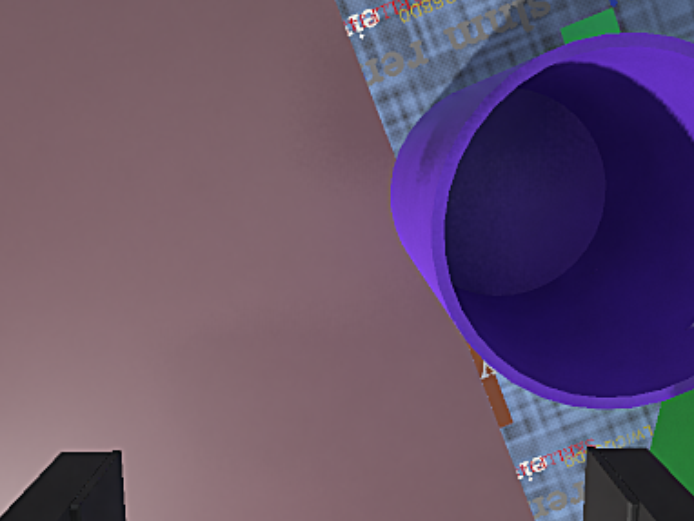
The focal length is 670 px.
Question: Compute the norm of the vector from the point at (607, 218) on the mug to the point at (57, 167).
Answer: 21.6 centimeters.

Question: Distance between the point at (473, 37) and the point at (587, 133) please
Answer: 5.8 centimeters.

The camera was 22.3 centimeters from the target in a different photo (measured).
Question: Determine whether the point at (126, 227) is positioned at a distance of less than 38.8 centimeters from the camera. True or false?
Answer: True.

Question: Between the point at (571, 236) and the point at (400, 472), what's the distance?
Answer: 12.2 centimeters.

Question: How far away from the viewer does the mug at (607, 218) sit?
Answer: 25.9 centimeters.

